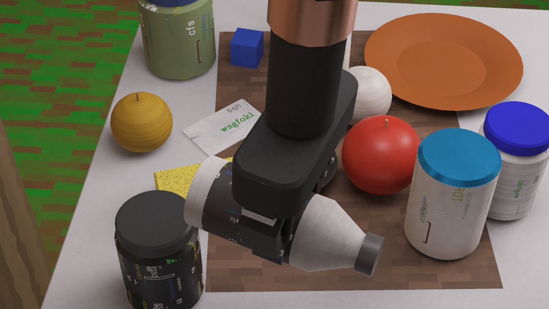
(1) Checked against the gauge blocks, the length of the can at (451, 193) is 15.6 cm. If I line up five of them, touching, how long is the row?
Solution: 78 cm
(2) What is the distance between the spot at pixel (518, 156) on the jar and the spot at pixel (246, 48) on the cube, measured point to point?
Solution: about 44.3 cm
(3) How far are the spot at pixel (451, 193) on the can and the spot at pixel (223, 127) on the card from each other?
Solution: about 36.6 cm
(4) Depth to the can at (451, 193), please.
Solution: about 83.9 cm
